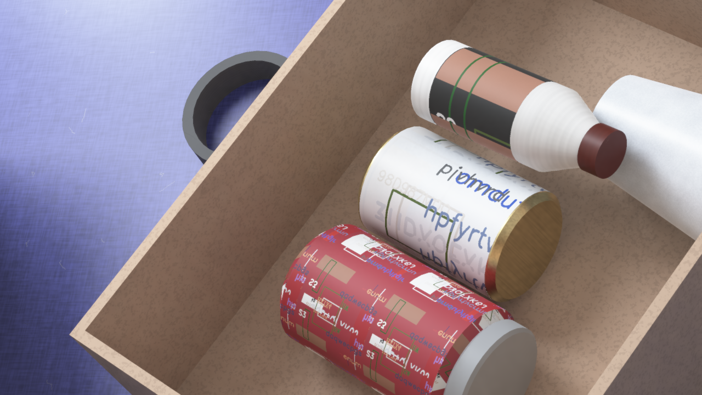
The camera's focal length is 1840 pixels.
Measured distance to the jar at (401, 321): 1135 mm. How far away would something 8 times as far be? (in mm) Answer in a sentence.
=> It works out to 9080 mm.
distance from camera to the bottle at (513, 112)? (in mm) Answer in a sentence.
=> The distance from the camera to the bottle at (513, 112) is 1150 mm.
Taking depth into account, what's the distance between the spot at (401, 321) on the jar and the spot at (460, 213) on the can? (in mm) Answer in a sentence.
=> Measured point to point, the spot at (401, 321) on the jar and the spot at (460, 213) on the can are 84 mm apart.
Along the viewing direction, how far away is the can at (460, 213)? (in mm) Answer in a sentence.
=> The can at (460, 213) has a depth from the camera of 1169 mm.
